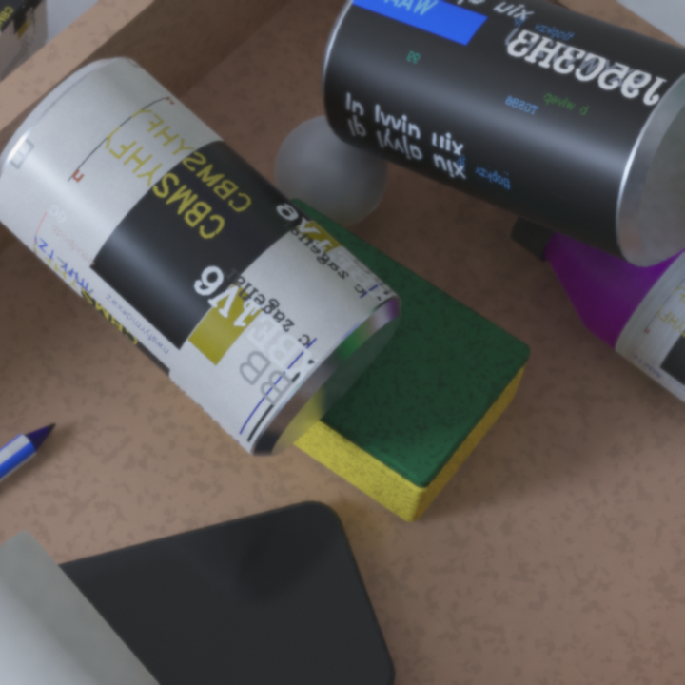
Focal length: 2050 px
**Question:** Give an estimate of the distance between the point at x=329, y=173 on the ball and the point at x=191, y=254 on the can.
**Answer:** 11.1 cm

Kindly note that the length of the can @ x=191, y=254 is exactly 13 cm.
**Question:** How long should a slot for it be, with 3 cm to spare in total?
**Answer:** 16 cm

